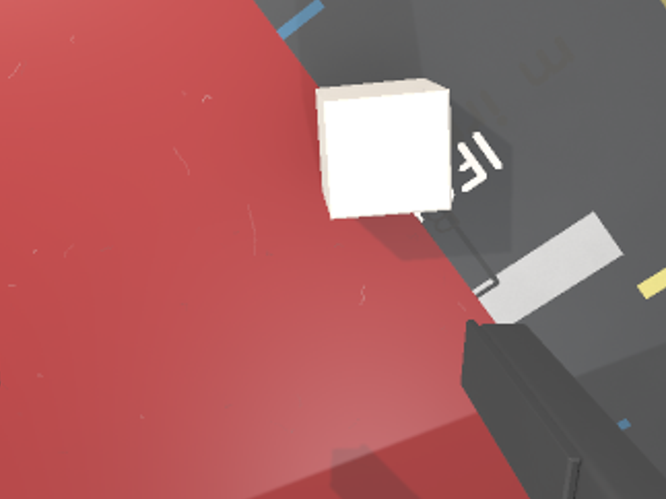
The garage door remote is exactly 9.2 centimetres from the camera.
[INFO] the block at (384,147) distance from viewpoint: 17.5 centimetres
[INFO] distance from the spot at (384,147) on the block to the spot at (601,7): 7.5 centimetres
